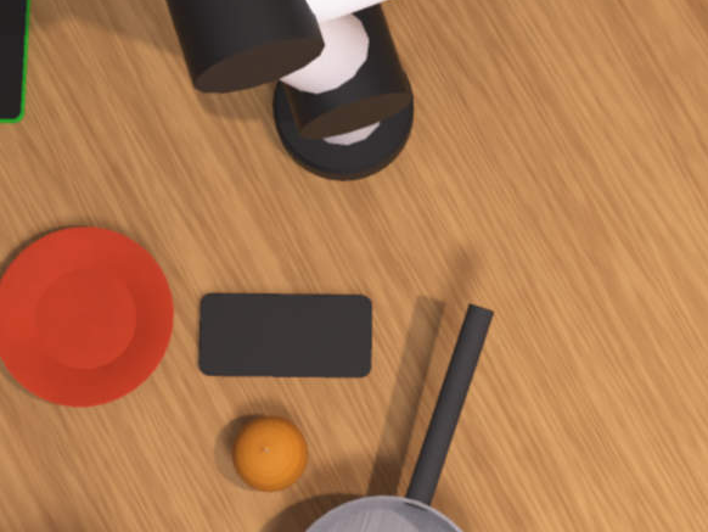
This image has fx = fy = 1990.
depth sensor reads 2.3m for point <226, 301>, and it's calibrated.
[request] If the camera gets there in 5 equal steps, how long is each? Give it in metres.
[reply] 0.46m
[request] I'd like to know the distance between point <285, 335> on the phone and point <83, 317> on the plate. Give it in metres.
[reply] ~0.23m
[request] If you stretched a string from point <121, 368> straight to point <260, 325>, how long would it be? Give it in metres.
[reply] ~0.17m
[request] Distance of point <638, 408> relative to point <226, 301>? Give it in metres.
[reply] ~0.49m
